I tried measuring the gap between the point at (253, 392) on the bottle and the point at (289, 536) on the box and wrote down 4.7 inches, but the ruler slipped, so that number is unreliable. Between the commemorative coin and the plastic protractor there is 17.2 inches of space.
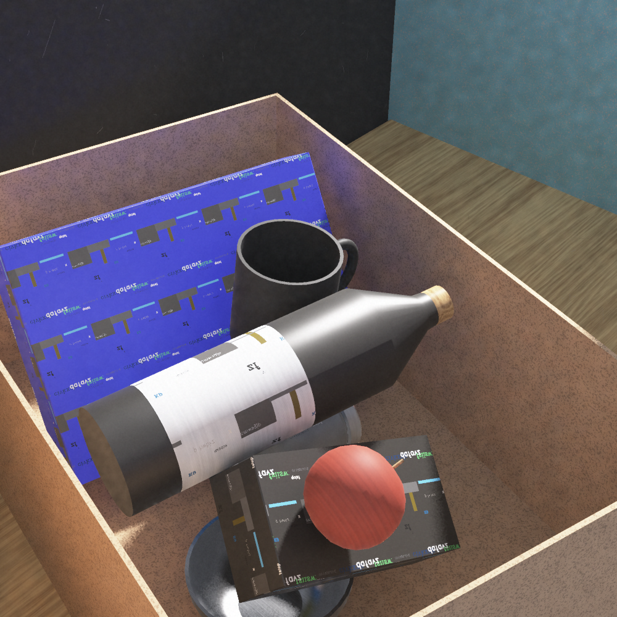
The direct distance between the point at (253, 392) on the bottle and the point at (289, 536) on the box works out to 4.3 inches.
